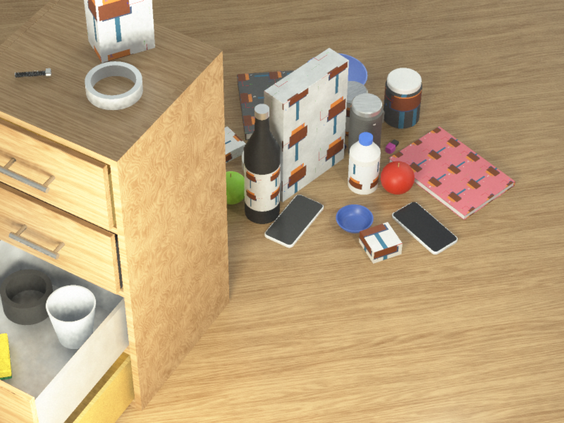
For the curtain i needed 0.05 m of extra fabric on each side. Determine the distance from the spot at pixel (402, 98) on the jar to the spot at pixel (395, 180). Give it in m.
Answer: approximately 0.22 m
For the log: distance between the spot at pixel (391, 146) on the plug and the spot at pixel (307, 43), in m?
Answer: approximately 0.42 m
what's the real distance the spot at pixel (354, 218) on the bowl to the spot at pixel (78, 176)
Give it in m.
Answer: approximately 0.92 m
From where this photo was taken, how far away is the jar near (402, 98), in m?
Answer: approximately 3.36 m
